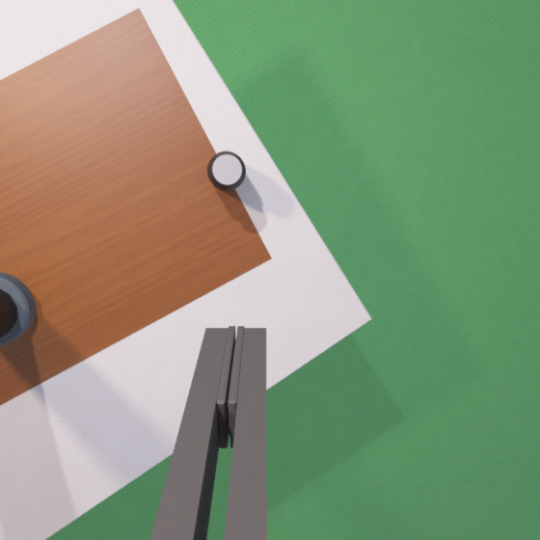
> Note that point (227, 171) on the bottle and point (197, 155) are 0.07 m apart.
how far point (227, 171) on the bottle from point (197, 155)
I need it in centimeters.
7 centimeters
